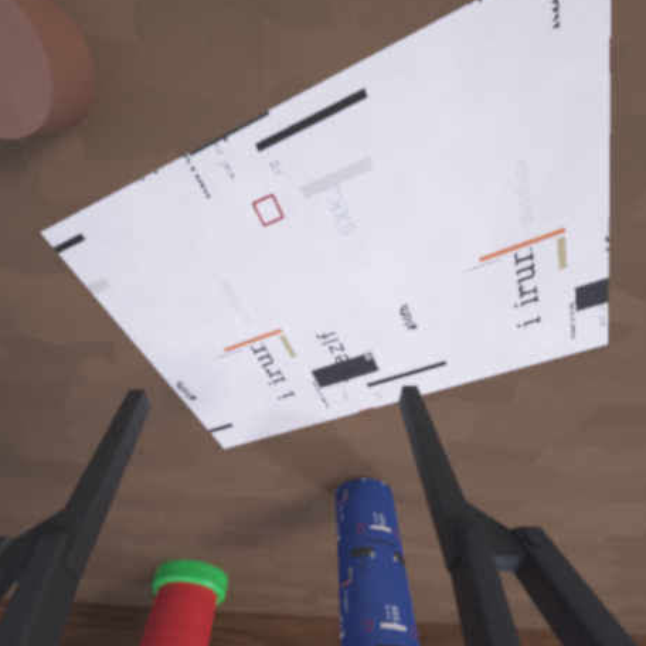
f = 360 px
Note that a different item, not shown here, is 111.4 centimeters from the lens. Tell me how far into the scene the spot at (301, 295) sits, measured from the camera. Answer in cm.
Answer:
23.1 centimeters.
